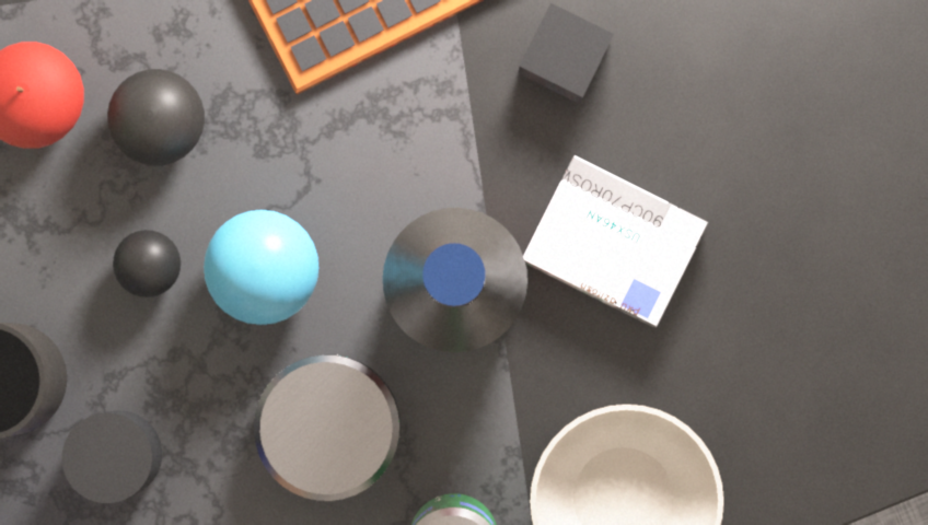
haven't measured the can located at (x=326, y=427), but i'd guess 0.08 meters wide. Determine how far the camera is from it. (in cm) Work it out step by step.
Actual size ≈ 8.5 cm
Edges: (254, 427), (399, 427)
Apparent size = 399 − 254 = 145 px
Focal length ≈ 2580 px
Depth = focal length × actual size ÷ apparent size = 2580 × 8.5 ÷ 145 = 151.2 cm
